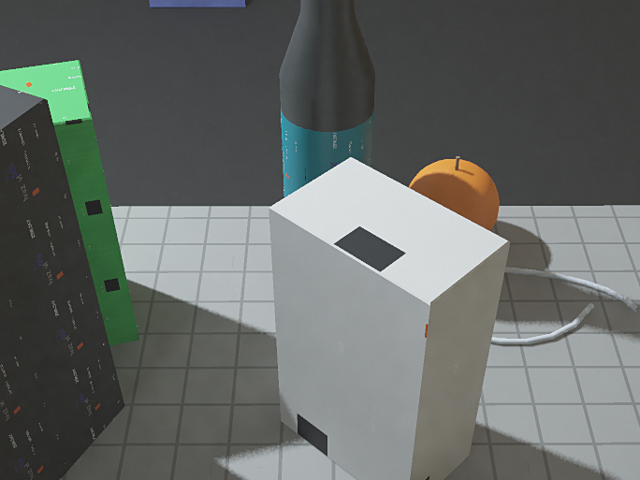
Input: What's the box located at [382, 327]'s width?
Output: about 11 cm
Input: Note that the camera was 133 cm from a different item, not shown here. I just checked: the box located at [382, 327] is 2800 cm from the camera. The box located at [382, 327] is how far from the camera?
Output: About 41 cm, going by the photo. Is 2800 cm a typo?
